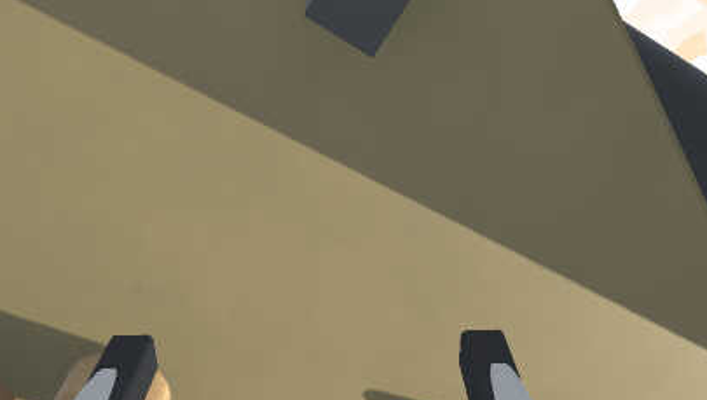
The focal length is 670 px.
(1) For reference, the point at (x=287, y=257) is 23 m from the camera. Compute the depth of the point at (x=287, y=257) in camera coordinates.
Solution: That 23 m doesn't fit this picture. I'd estimate 23.2cm.
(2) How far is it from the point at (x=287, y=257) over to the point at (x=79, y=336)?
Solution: 8.6cm.
